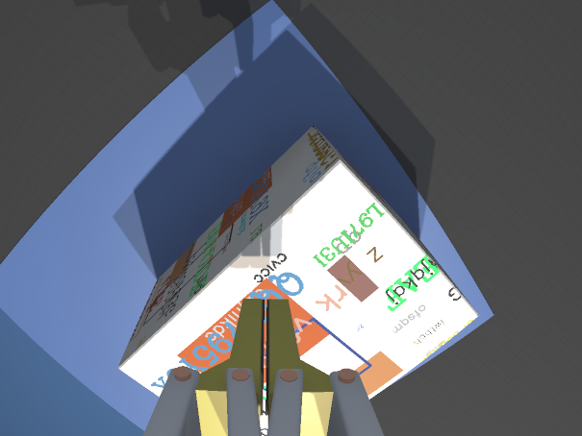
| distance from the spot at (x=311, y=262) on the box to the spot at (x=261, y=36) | 5.3 inches |
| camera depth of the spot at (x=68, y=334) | 11.3 inches |
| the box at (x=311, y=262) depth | 6.7 inches |
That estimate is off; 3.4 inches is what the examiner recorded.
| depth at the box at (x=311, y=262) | 3.4 inches |
